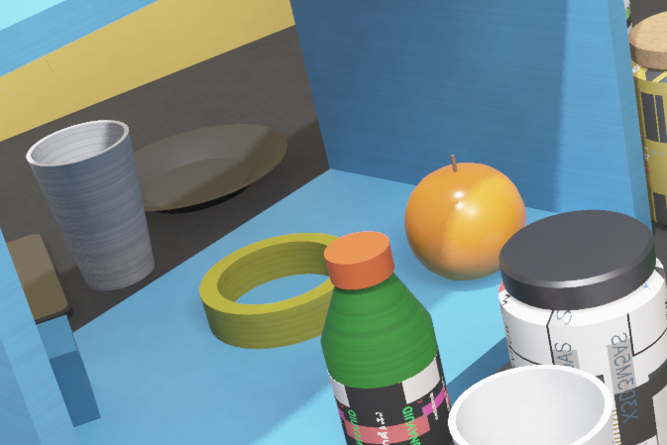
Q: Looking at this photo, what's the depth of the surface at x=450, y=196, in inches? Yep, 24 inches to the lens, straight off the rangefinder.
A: 24
